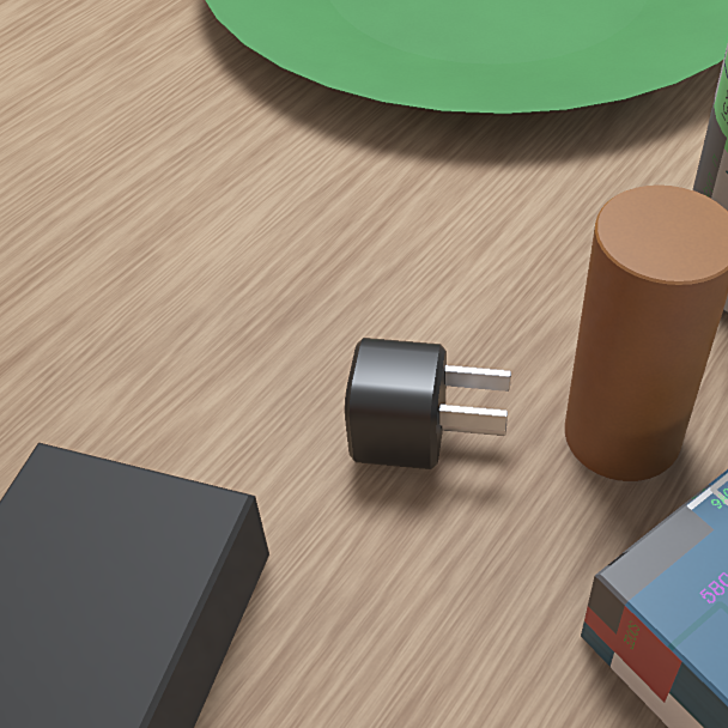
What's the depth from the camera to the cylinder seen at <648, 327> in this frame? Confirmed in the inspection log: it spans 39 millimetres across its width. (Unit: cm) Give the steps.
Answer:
Physical span = 3.9 cm (your figure)
Edges: (582, 313), (709, 352)
Apparent span = √((709 − 582)² + (352 − 313)²) = 133 px
Focal length ≈ 1030 px
Depth = focal length × physical span / apparent span = 1030 × 3.9 / 133 = 30.2 cm
